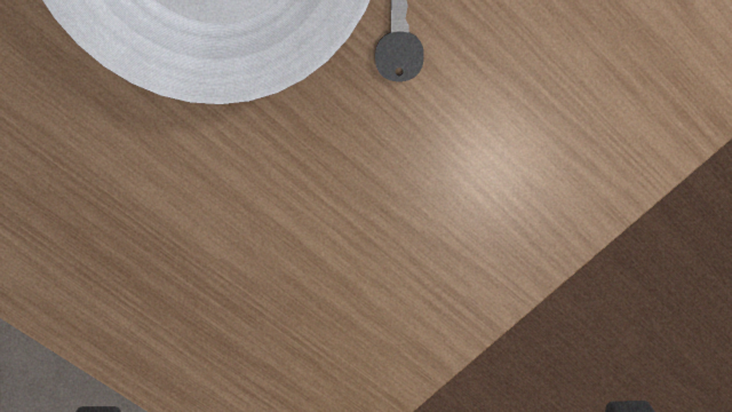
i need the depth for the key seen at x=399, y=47 about 27.6 centimeters
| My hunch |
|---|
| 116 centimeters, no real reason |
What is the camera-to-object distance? about 27.6 centimeters
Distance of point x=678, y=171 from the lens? about 30.2 centimeters
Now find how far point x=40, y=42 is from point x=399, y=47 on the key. about 17.4 centimeters
